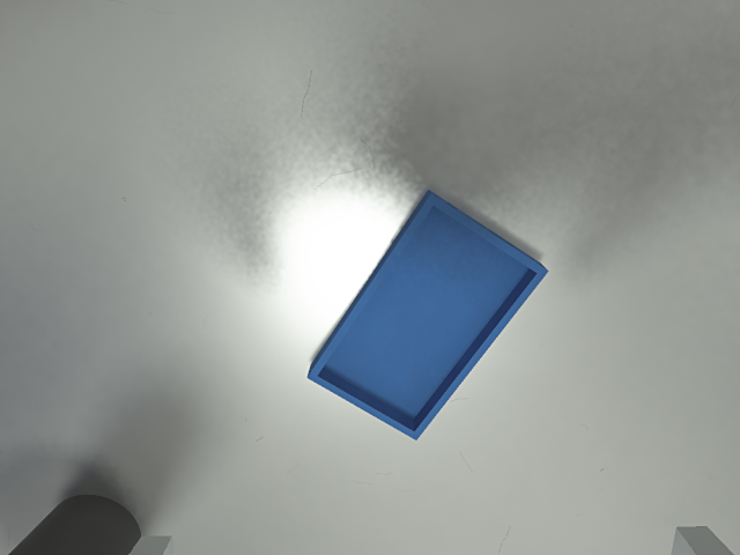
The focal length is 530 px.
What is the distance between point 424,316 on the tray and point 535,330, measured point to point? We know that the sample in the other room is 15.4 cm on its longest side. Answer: around 5 cm
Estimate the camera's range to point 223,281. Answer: around 22.9 cm
